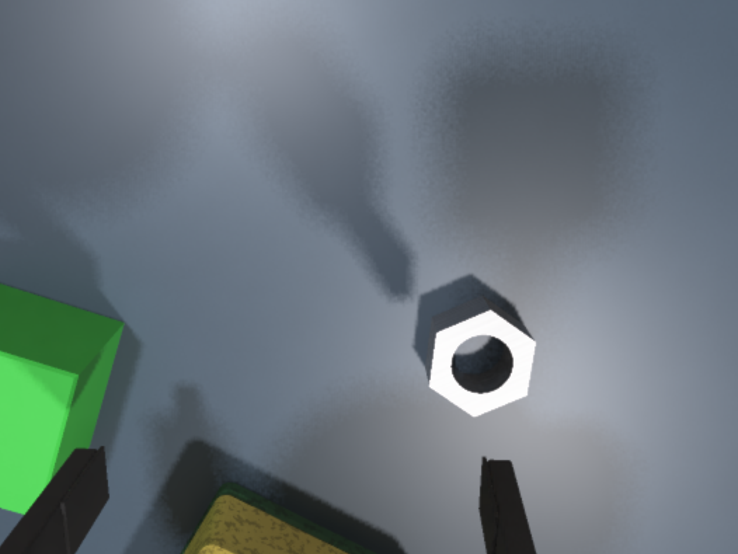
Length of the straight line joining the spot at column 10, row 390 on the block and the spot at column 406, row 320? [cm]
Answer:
Somewhere around 9.9 centimetres.
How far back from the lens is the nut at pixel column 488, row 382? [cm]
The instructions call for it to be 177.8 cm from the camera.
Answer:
Its depth is about 21.3 centimetres.
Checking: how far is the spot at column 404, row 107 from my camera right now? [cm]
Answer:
I'd say 20.1 centimetres.
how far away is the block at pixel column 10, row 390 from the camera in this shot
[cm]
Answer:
17.8 centimetres or so.
